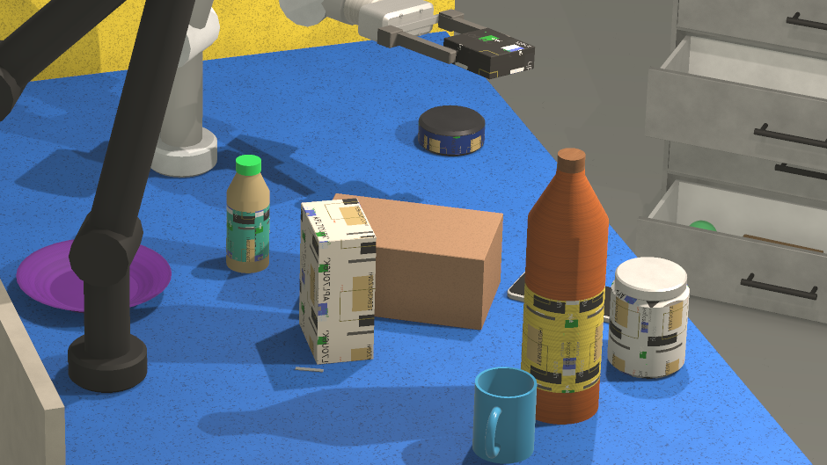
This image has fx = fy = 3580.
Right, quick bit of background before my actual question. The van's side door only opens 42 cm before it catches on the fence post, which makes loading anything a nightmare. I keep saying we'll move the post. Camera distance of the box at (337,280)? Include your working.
Real size ≈ 18.4 cm
Edge pixels: (336, 362), (338, 200)
Size in pixels = sqrt((338 - 336)^2 + (362 - 200)^2) = 162 px
Distance = focal length * real size / size in pixels = 3580 * 18.4 / 162 = 406.6 cm
